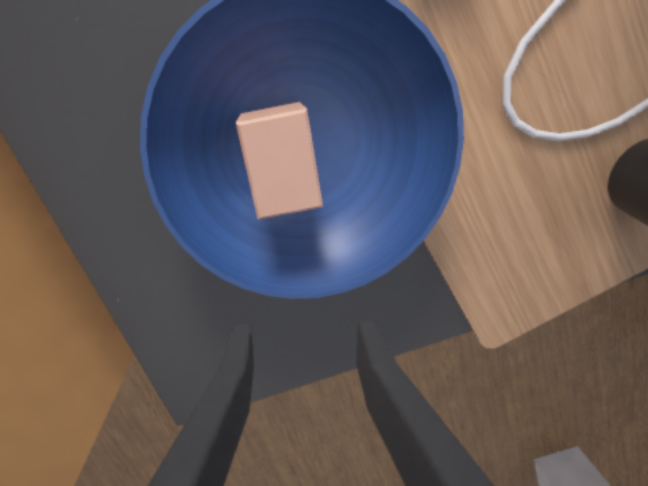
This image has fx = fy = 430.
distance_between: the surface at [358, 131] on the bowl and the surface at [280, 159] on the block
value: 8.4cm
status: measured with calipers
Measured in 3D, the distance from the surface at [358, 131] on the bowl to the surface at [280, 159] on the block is 8.4cm.
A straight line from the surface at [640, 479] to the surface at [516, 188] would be 204.4cm long.
